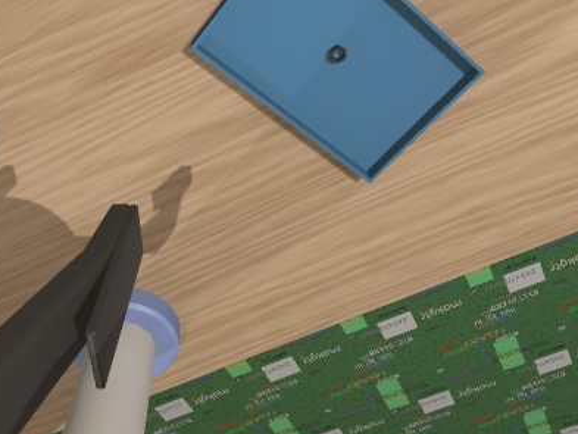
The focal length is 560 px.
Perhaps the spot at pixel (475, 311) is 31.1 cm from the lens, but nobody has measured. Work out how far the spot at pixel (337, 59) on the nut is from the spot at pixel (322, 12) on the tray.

around 3.1 cm

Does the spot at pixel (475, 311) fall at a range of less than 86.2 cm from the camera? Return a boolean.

false

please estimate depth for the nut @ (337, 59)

around 34.9 cm

